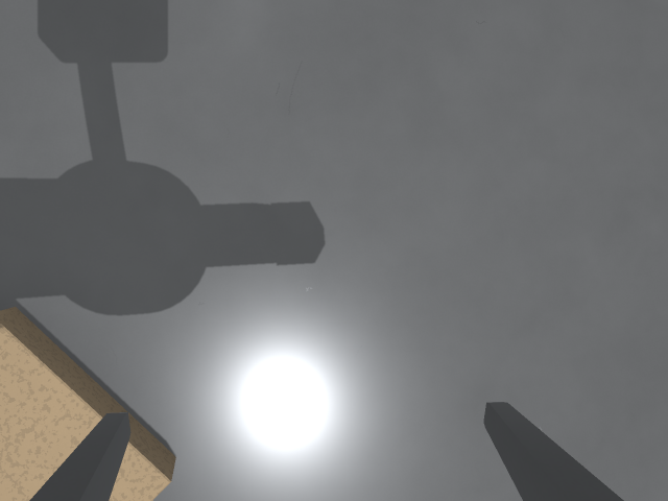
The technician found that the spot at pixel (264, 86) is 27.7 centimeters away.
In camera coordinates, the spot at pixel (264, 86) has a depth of 27.7 centimeters.
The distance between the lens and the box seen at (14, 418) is 21.9 centimeters.
